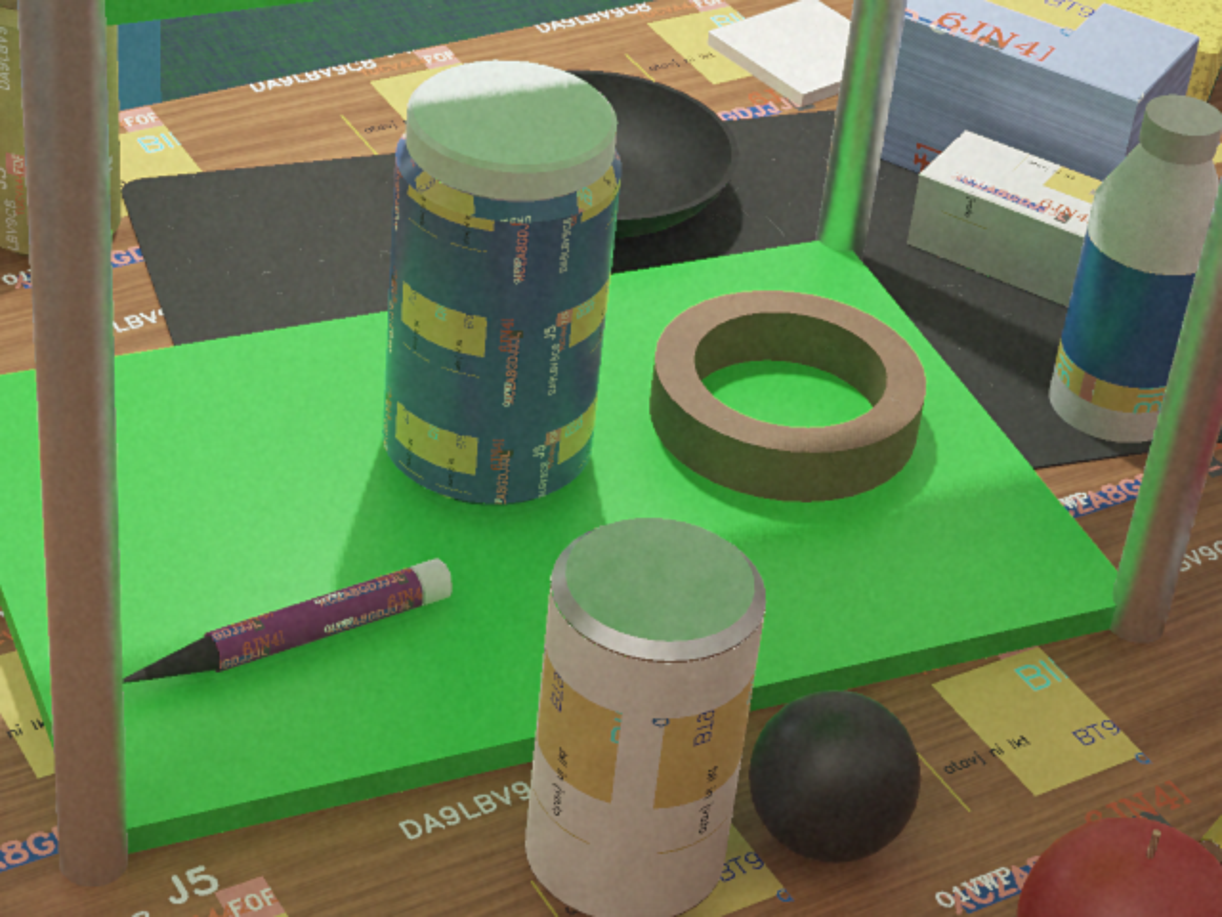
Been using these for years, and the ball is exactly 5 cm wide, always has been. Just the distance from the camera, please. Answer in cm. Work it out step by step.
Actual span = 5.0 cm (as stated)
Endpoints: (749, 776), (919, 776)
Span in pixels = 919 - 749 = 170 px
Focal length ≈ 2770 px
Depth = focal length · actual span / span in pixels = 2770 · 5.0 / 170 = 81.5 cm
